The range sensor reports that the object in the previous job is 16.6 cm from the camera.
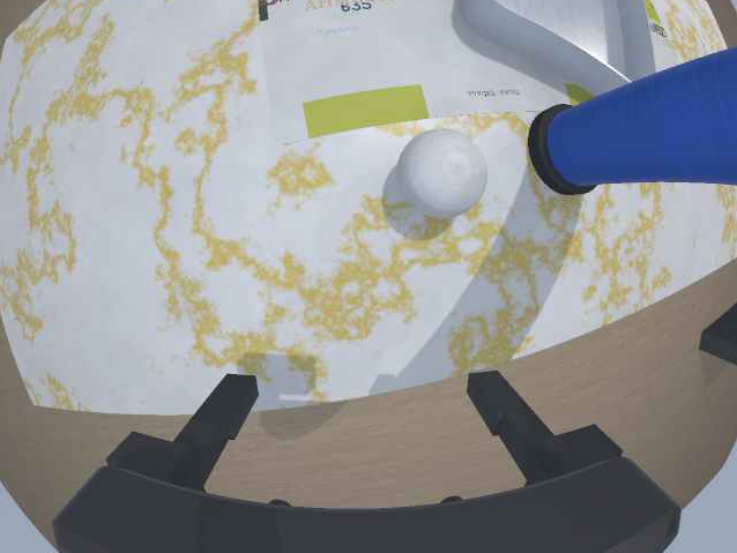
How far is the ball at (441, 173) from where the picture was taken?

18.4 cm

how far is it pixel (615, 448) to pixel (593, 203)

28.8 cm

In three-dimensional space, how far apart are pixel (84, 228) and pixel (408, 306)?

34.2 cm

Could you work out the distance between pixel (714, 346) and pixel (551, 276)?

202.7 cm

